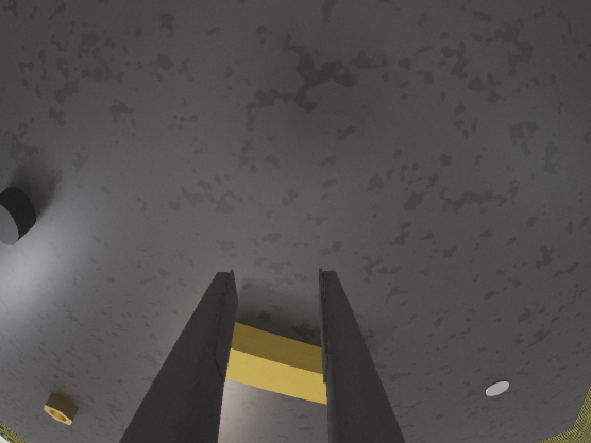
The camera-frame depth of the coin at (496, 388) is 260 millimeters.
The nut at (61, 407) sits 320 millimeters from the camera.
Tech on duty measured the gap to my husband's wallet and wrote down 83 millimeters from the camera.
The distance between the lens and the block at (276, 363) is 215 millimeters.
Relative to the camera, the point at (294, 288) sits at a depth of 210 millimeters.
